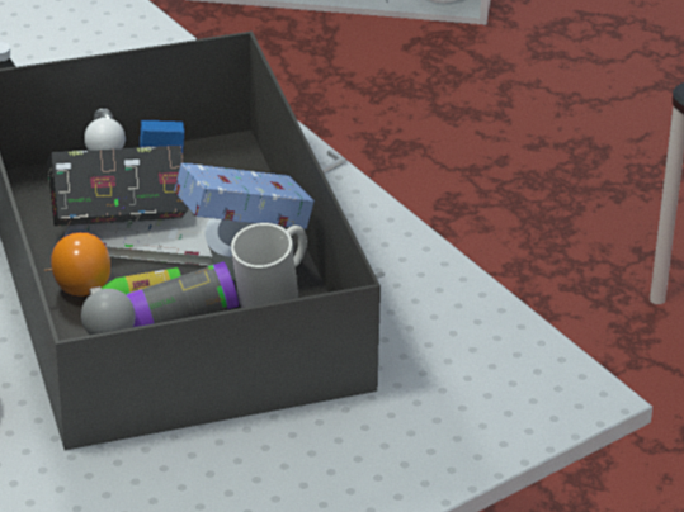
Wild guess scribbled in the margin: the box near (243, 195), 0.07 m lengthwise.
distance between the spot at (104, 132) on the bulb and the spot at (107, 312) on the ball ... 0.38 m
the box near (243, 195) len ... 0.18 m
